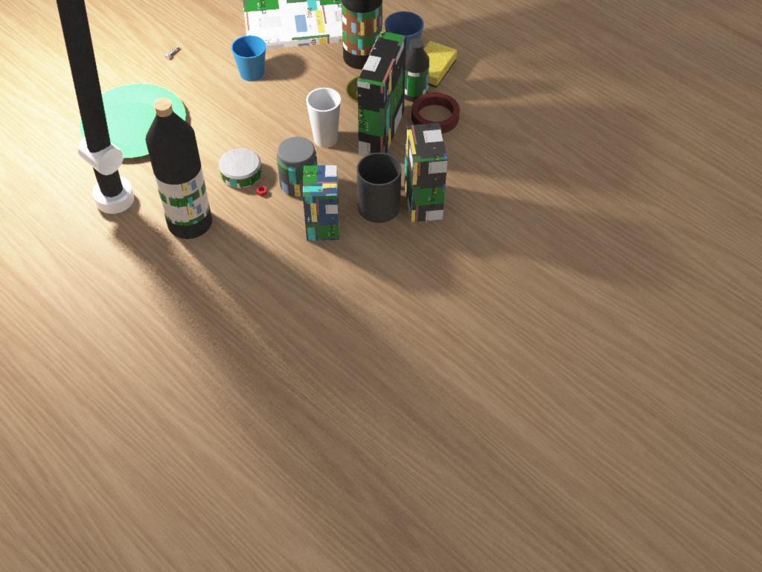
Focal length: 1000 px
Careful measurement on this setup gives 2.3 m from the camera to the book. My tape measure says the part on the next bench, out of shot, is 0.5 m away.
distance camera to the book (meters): 2.3
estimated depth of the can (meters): 2
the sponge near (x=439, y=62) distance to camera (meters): 2.2
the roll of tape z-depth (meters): 2.2
